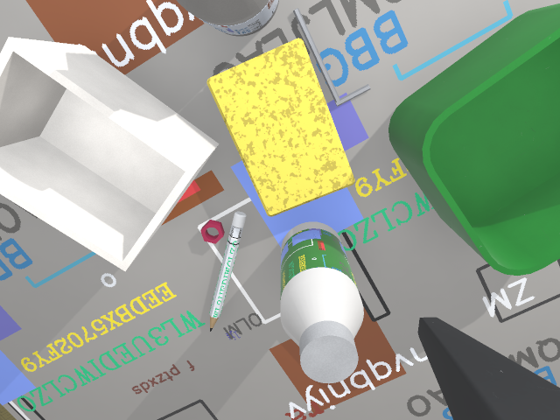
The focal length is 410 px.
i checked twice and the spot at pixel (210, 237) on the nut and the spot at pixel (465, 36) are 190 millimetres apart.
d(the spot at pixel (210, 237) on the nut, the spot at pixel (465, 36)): 190 millimetres
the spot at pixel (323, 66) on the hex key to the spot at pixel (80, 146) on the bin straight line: 151 millimetres
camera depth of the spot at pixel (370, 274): 275 millimetres
